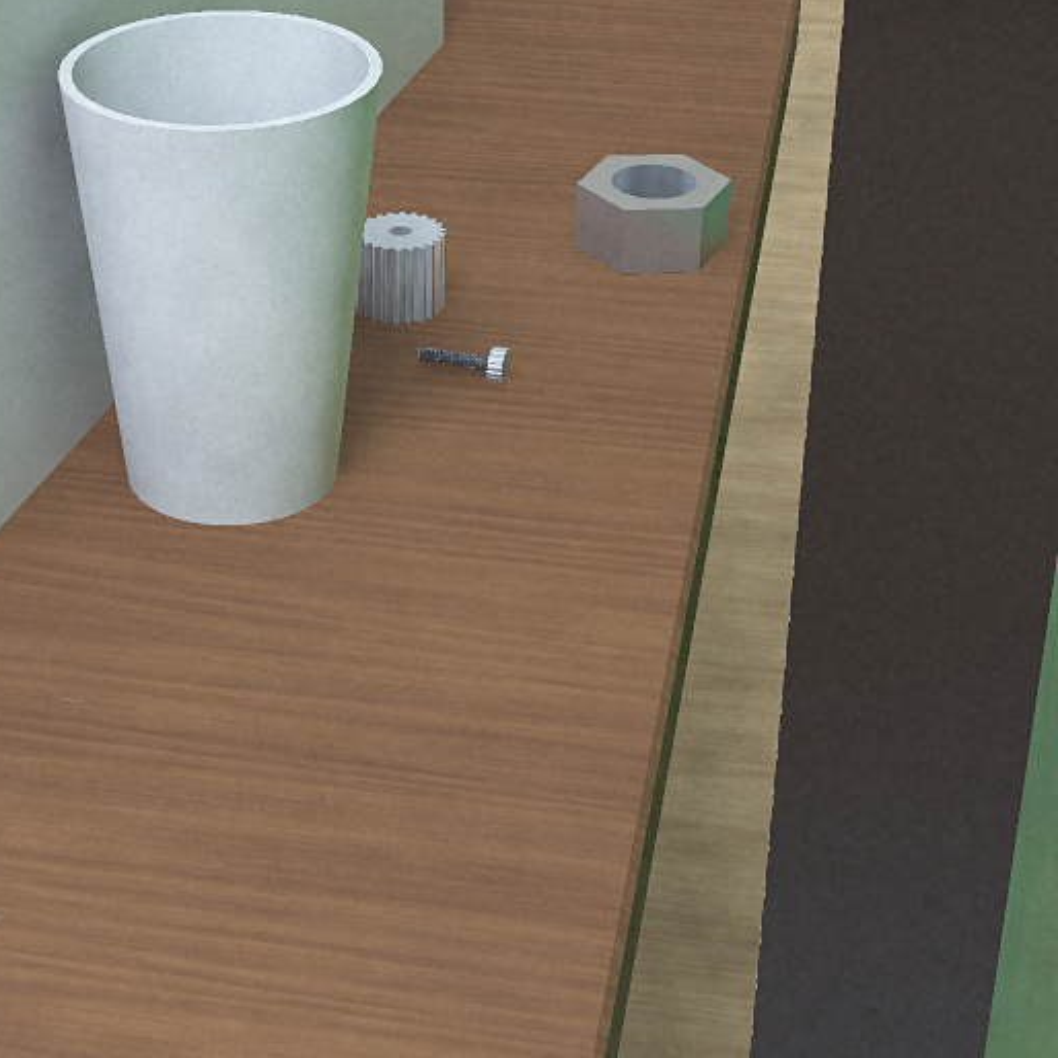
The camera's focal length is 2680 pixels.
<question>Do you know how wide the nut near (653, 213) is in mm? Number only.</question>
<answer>43</answer>
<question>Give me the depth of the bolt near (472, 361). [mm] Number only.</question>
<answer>711</answer>
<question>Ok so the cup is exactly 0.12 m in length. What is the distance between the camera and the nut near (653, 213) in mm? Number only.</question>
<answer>737</answer>
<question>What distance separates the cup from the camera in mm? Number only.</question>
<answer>590</answer>
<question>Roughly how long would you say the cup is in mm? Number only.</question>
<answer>120</answer>
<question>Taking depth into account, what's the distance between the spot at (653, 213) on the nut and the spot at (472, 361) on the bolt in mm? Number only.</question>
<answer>82</answer>
